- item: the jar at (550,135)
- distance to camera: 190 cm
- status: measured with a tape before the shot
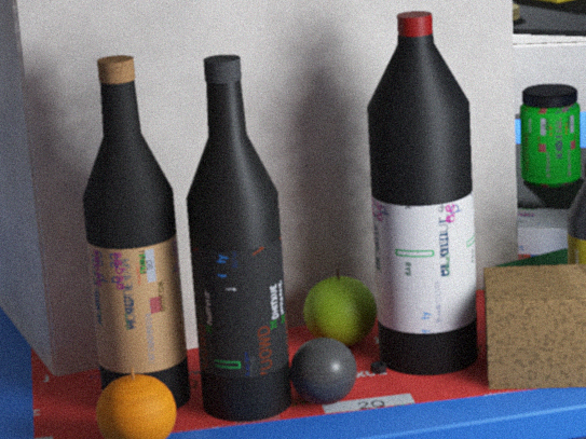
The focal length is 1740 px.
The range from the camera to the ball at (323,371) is 138 cm.
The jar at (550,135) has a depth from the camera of 190 cm.
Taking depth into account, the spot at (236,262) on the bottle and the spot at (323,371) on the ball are 12 cm apart.
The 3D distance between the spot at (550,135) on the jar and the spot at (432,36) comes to 52 cm.
